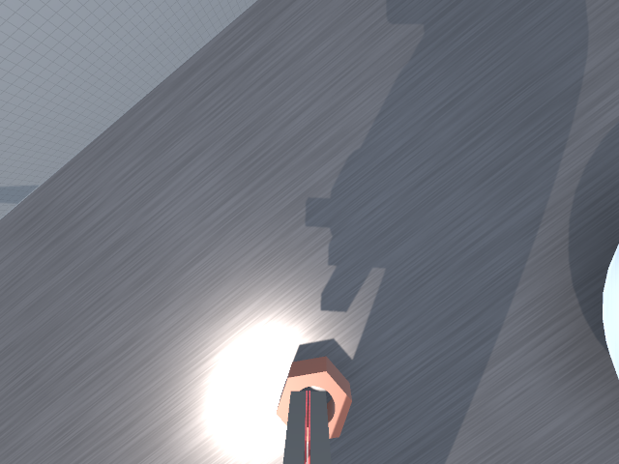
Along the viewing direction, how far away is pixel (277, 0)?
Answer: 19.2 centimeters.
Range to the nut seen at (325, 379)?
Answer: 17.6 centimeters.
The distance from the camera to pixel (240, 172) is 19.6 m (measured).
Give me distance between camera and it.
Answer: Roughly 19.6 centimeters. The 19.6 m figure must have the wrong number or unit.
